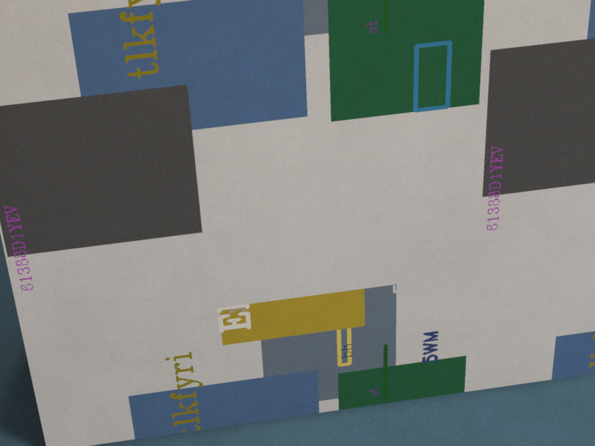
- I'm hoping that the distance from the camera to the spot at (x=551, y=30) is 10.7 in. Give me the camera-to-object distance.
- About 13.9 in
